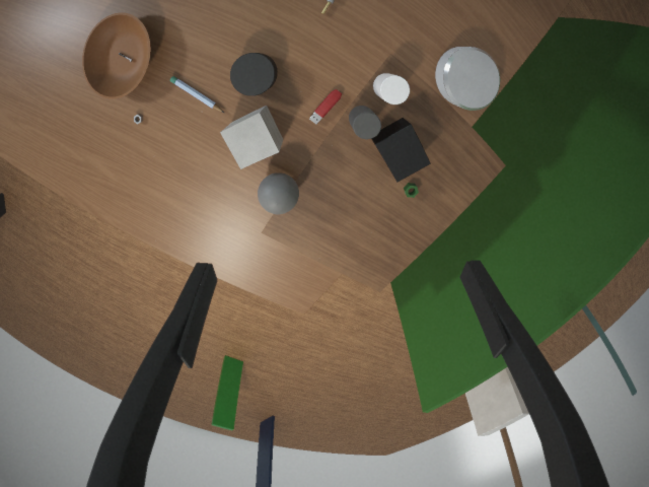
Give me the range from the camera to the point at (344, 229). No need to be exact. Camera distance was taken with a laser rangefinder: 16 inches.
16 inches
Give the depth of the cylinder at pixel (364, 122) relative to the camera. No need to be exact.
Around 11 inches
